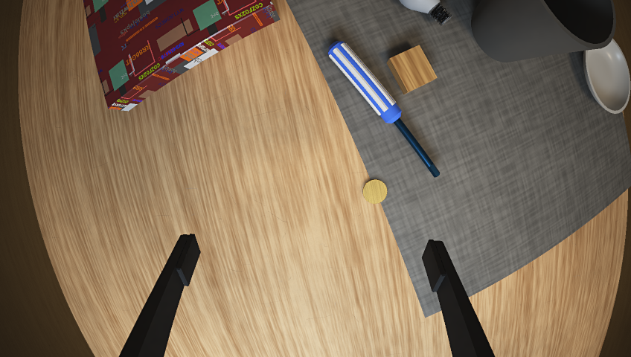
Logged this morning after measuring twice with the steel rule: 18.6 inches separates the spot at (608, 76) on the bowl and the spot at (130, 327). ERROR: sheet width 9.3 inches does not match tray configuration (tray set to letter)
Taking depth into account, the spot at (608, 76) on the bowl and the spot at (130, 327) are 18.6 inches apart.
